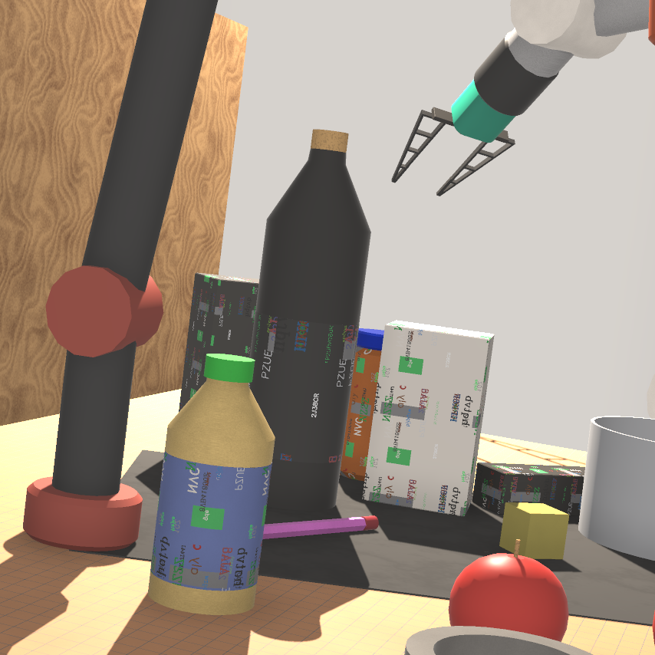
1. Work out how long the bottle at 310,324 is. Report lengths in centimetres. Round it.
Maybe 31cm.
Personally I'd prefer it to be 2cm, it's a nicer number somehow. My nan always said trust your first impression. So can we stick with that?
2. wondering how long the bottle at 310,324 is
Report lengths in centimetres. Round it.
Around 31cm long.
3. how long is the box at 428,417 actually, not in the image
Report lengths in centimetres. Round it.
My estimate is 16cm.
